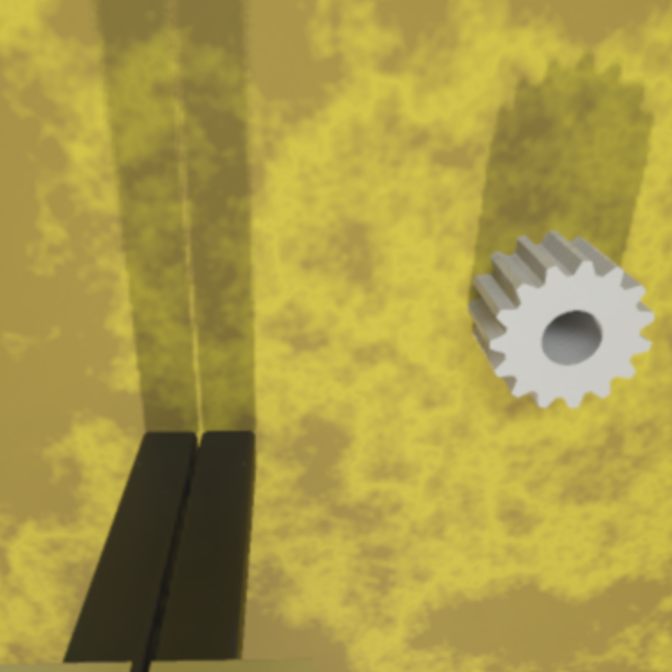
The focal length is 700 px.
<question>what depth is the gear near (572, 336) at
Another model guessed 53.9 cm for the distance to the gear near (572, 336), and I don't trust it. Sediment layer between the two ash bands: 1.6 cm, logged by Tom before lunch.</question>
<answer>14.6 cm</answer>
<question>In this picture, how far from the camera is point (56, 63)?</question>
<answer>12.2 cm</answer>
